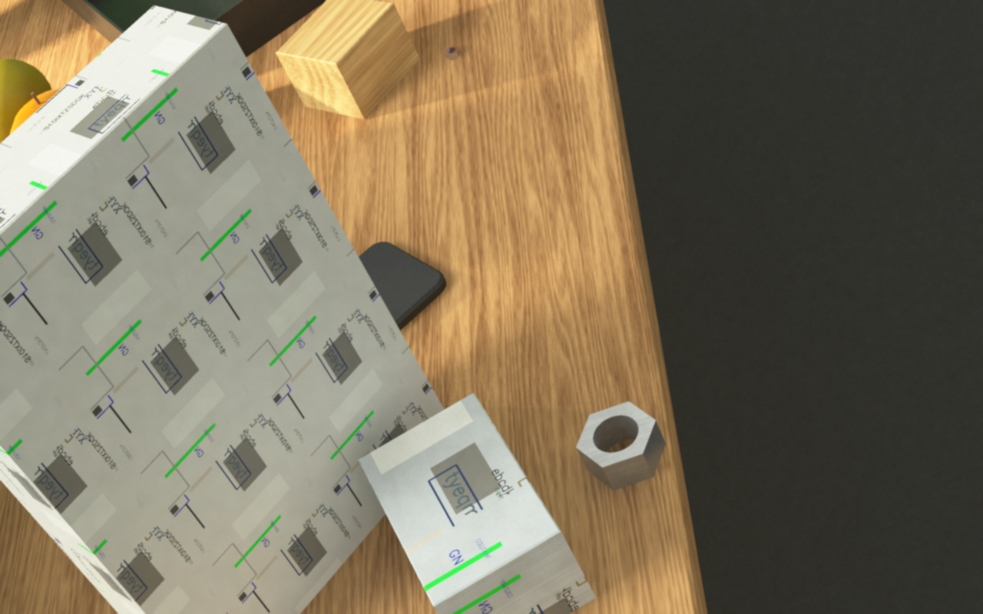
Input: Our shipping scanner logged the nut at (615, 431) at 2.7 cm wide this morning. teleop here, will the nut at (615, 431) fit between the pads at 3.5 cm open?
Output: yes
